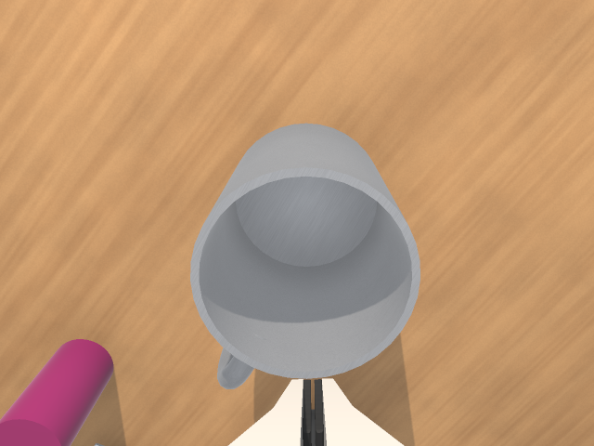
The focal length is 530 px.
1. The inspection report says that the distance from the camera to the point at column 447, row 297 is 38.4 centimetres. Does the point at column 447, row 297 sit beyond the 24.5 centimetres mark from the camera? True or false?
true
